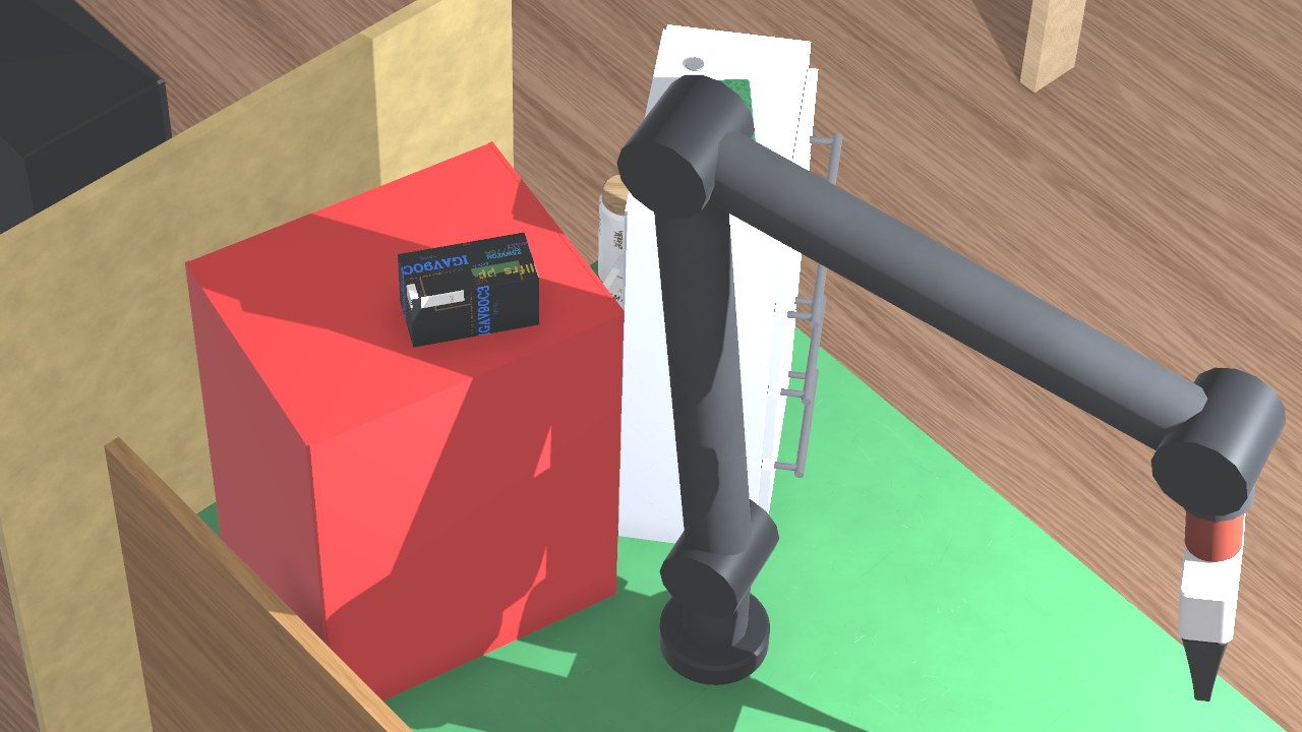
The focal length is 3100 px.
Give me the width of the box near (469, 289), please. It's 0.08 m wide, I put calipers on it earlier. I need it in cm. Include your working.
Actual size ≈ 8.0 cm (given)
So the width is 8.0 cm.
